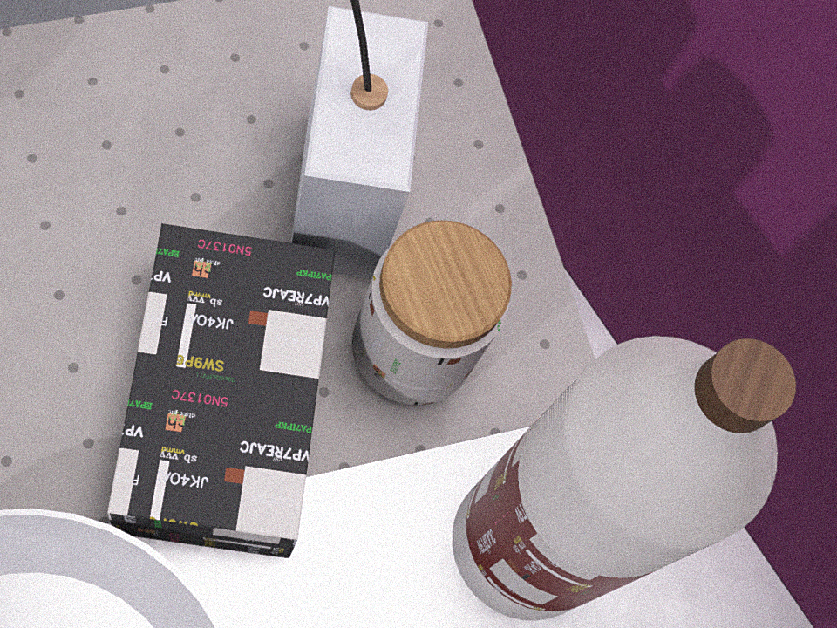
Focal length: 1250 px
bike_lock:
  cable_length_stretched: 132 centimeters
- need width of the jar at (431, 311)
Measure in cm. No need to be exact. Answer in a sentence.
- The jar at (431, 311) has a width of 7 centimeters.
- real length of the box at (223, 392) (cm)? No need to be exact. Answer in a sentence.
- Along its longest axis, the box at (223, 392) measures 17 centimeters.
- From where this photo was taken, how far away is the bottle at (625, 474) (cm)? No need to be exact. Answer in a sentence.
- The range from the camera to the bottle at (625, 474) is 48 centimeters.
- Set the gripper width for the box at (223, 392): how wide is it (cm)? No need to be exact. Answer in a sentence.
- Edge to edge, the box at (223, 392) spans 10 centimeters.
